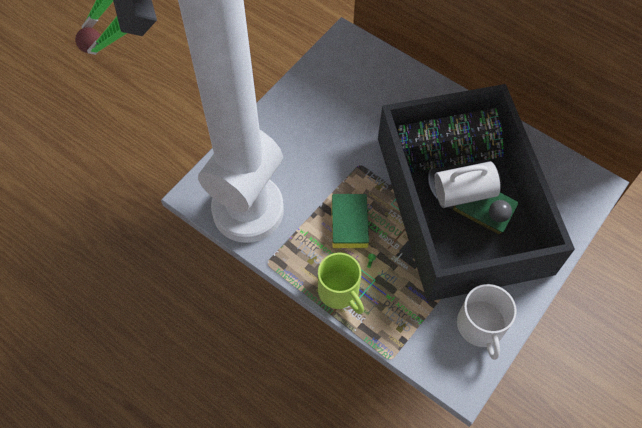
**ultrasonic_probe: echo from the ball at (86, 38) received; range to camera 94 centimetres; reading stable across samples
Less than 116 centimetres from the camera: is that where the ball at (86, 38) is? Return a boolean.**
true

